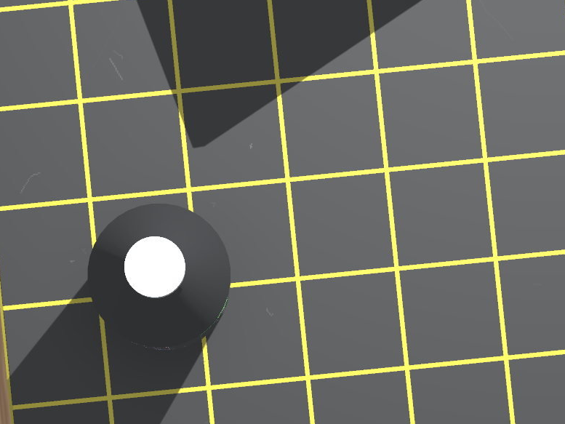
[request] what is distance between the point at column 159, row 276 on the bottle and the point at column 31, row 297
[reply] Roughly 0.31 meters.
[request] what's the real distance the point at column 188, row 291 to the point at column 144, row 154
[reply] Around 0.25 meters.
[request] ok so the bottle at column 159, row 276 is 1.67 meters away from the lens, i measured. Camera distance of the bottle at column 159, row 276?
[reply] 1.67 meters from the camera.
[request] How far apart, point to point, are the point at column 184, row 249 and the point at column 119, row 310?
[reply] 0.06 meters
